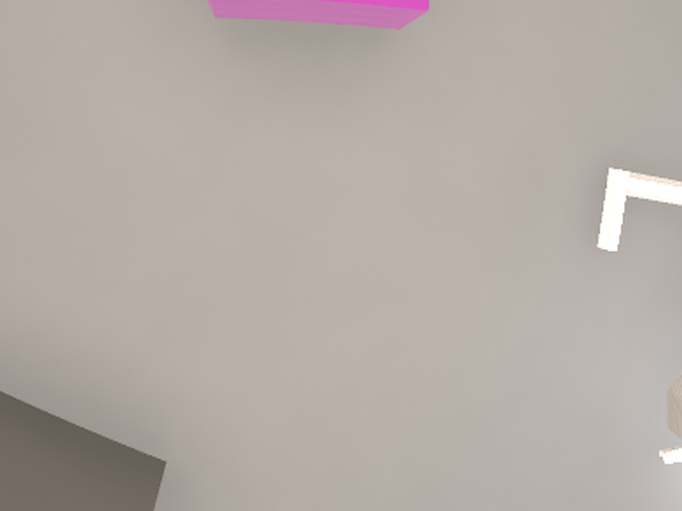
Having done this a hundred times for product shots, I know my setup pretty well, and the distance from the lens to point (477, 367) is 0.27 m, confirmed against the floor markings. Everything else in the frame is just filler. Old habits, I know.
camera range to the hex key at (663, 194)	0.255 m
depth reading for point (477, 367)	0.27 m
